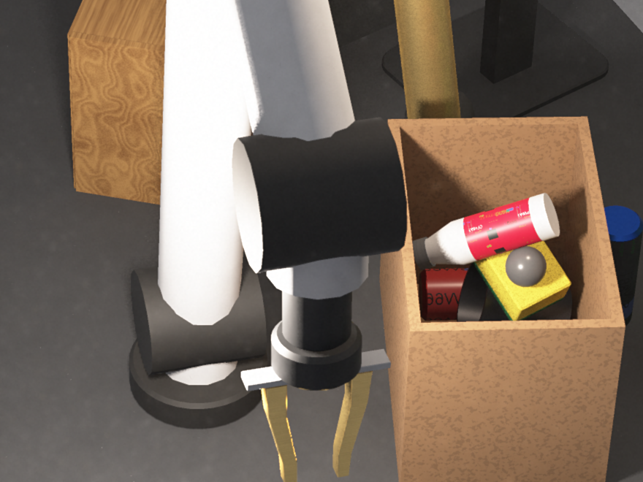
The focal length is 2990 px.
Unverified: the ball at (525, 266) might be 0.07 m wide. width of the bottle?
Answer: 0.04 m
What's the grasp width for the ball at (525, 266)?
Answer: 0.04 m
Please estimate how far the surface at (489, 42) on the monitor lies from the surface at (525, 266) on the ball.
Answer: 0.5 m
